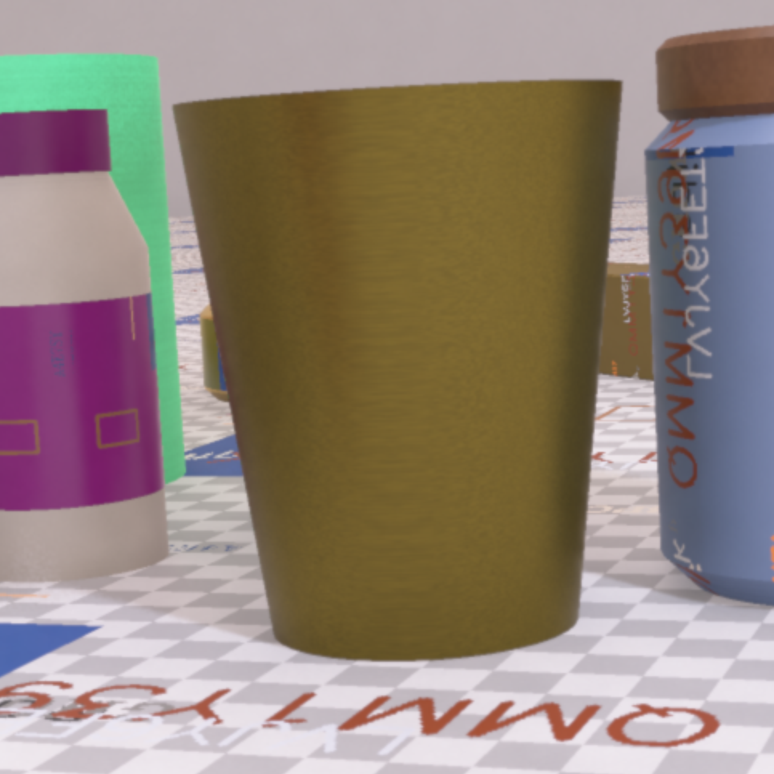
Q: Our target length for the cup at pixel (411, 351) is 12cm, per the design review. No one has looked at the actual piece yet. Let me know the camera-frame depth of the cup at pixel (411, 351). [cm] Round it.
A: 32
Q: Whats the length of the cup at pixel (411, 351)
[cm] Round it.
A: 9
